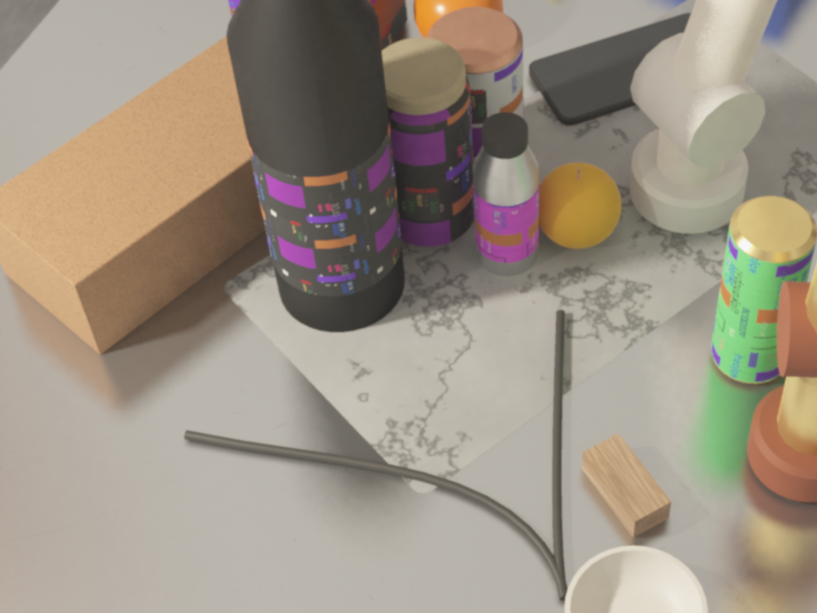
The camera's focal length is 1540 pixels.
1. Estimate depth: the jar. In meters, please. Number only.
1.005
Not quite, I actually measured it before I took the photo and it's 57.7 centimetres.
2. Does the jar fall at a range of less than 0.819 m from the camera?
yes
